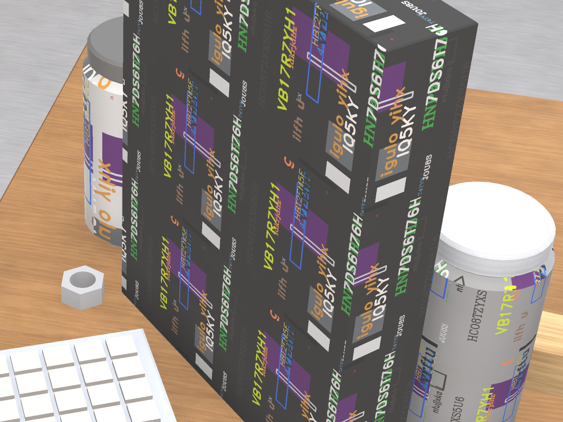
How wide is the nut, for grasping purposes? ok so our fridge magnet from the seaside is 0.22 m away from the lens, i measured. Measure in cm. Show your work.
Depth ≈ 84.5 cm
Opposite edges: (61, 287), (103, 287)
Apparent span = 103 − 61 = 42 px
Focal length ≈ 1330 px
Actual span = depth × apparent span / focal length = 84.5 × 42 / 1330 = 2.7 cm
